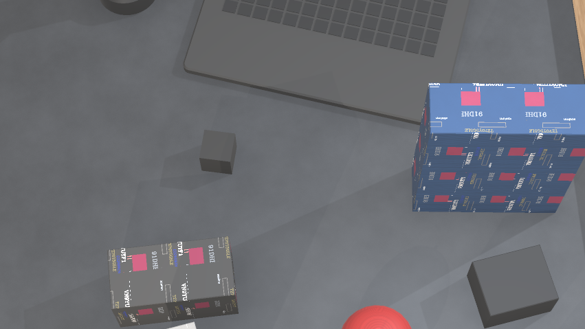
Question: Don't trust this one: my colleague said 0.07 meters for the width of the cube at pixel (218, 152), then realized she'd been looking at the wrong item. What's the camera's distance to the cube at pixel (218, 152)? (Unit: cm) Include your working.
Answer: True size ≈ 4.0 cm
Opposite edges: (201, 149), (235, 154)
Size in pixels = √((235 - 201)² + (154 - 149)²) = 34 px
Focal length ≈ 1210 px
Distance = focal length × true size / size in pixels = 1210 × 4.0 / 34 = 142.4 cm
